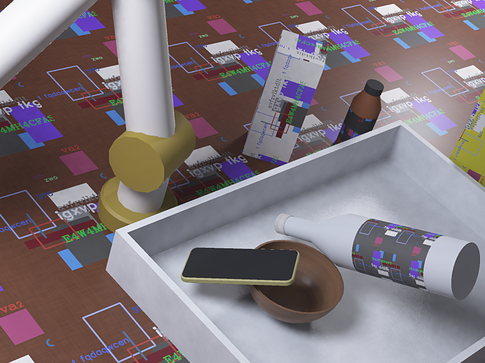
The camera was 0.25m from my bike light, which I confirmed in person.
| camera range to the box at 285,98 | 1.54m |
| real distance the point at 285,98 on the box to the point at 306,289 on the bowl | 0.31m |
